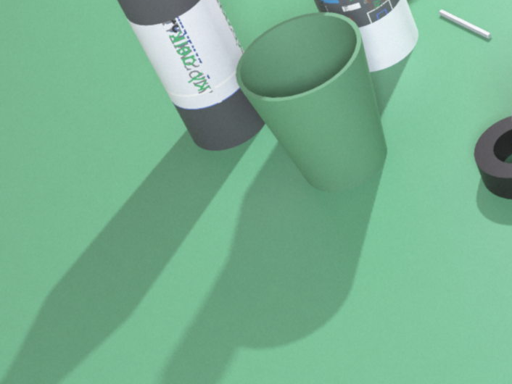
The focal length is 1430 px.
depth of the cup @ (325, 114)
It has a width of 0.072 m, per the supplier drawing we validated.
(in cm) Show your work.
Actual size: about 7.2 cm (your figure)
Edge pixels: (261, 116), (373, 91)
Size in pixels = sqrt((373 - 261)^2 + (116 - 91)^2) = 115 px
Distance = focal length * actual size / size in pixels = 1430 * 7.2 / 115 = 89.5 cm
